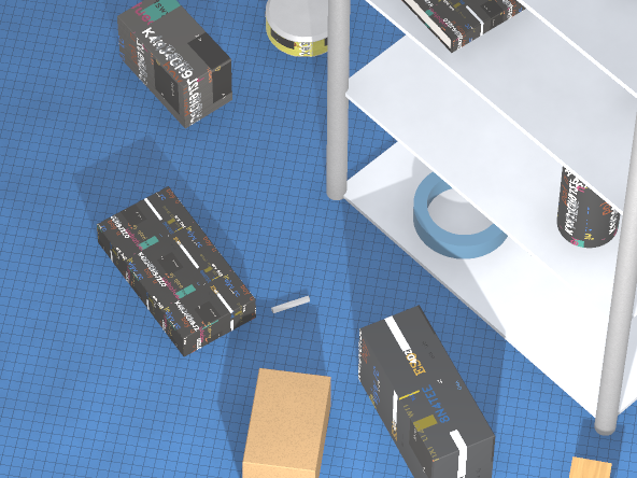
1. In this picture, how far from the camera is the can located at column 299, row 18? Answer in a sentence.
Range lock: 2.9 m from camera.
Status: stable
The camera is 2.9 m from the can located at column 299, row 18.
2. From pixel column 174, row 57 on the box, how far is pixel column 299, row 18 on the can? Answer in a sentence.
It comes to 0.12 m.
